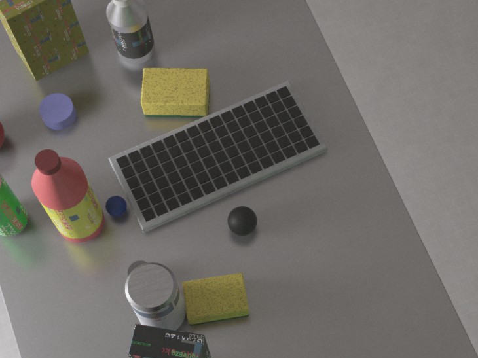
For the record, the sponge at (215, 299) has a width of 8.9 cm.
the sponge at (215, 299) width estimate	8.9 cm
